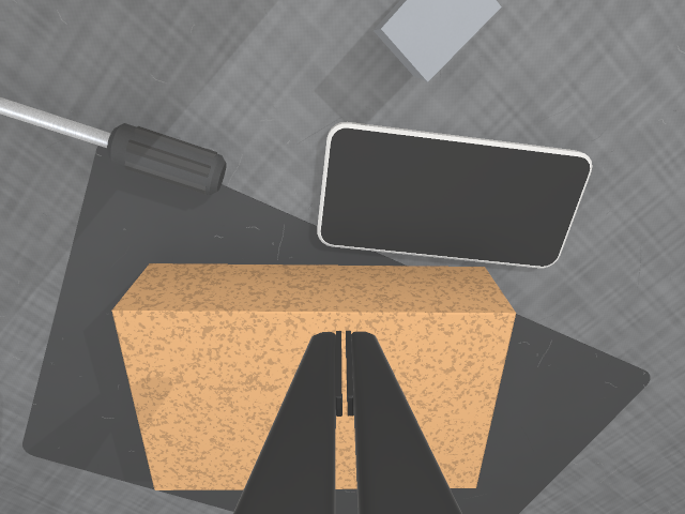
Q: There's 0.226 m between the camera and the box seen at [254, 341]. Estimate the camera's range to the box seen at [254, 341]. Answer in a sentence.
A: The range from the camera to the box seen at [254, 341] is 0.226 m.
